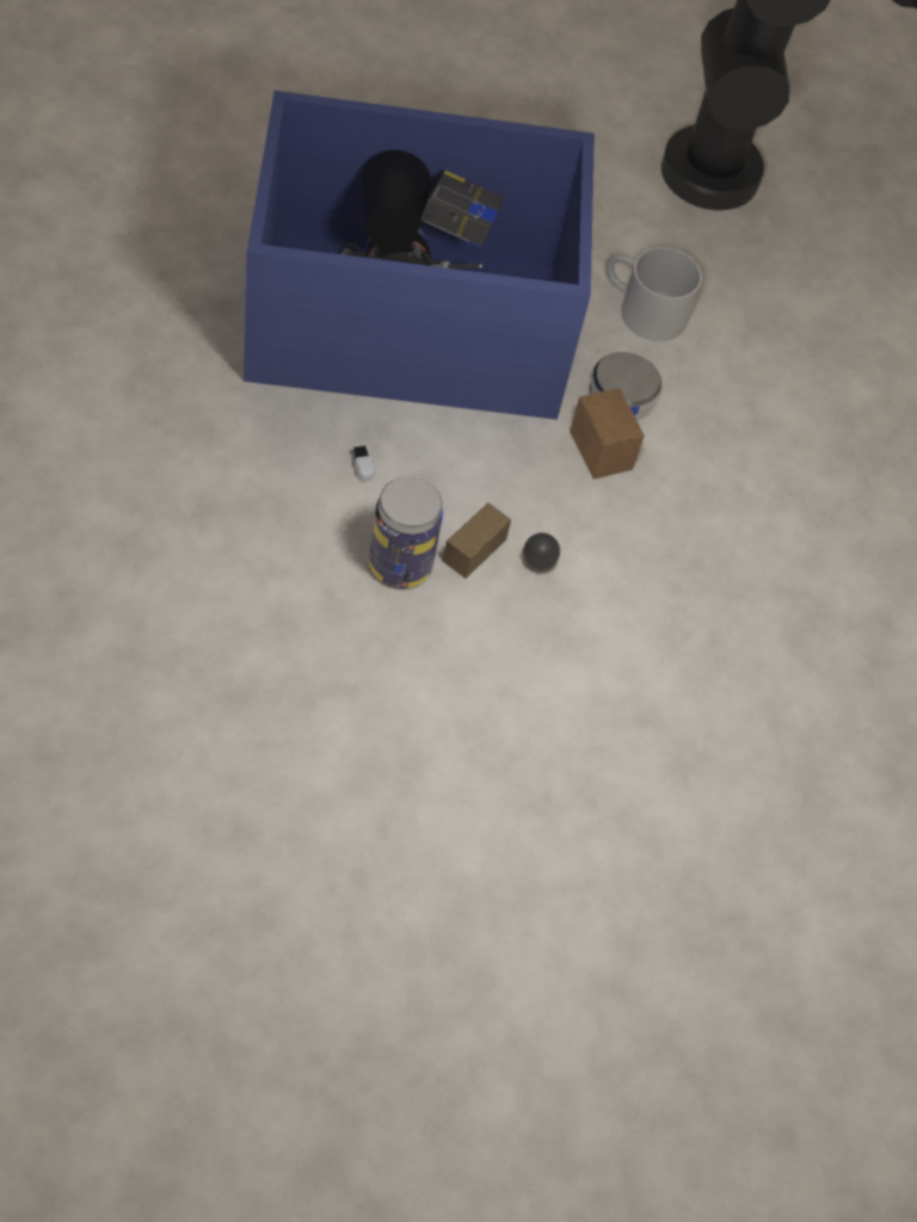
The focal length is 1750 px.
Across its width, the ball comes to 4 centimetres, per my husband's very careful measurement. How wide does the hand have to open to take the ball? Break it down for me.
Real size = 4.0 cm (your figure)
There's nothing to calculate: the width is 4.0 cm.
